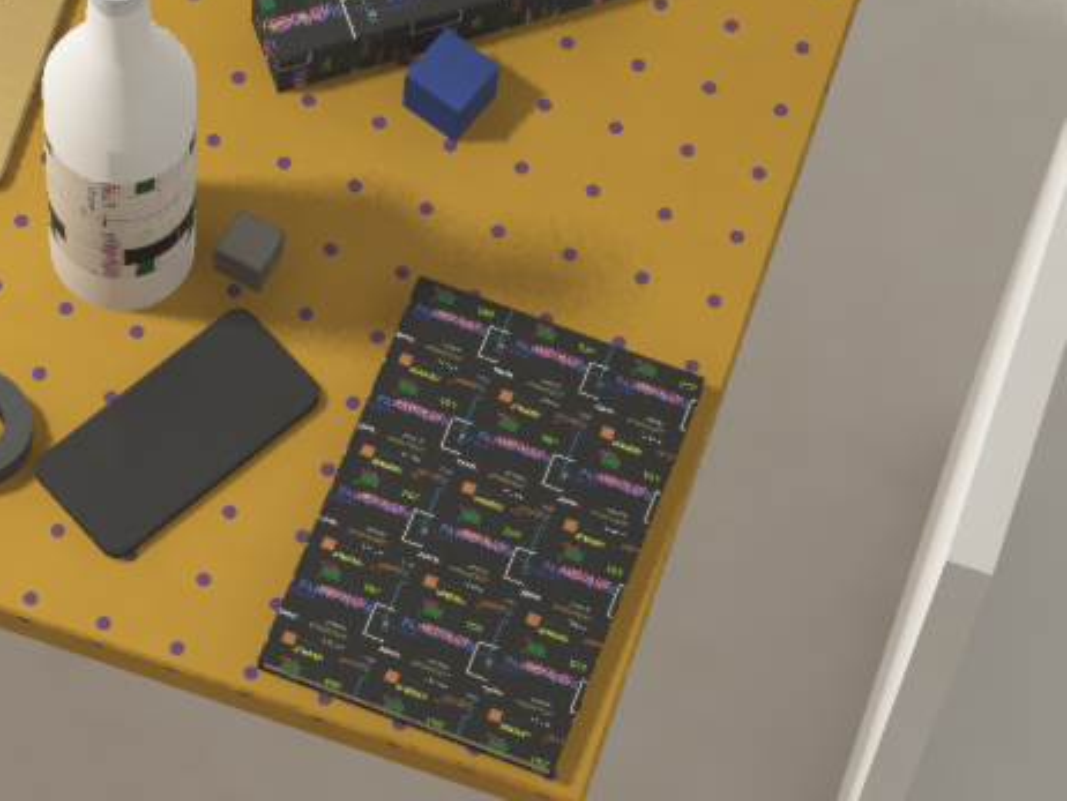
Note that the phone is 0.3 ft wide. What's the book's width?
0.7 ft
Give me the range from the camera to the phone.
11.5 ft
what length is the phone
0.6 ft
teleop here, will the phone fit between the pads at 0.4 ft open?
Yes
